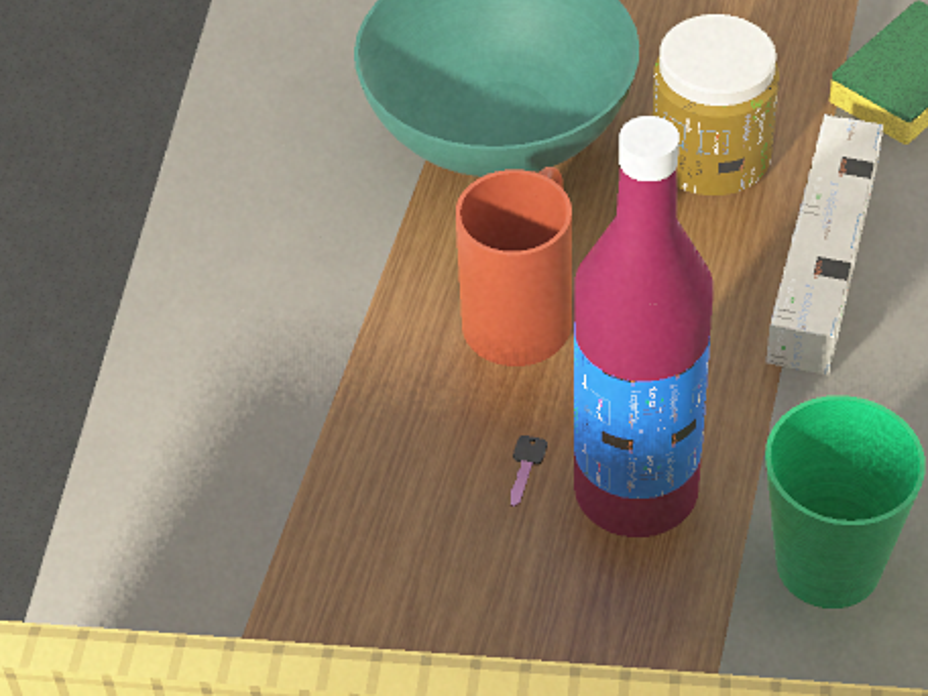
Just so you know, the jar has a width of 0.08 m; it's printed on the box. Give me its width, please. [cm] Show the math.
Actual span = 8.0 cm (your figure)
So the width is 8.0 cm.
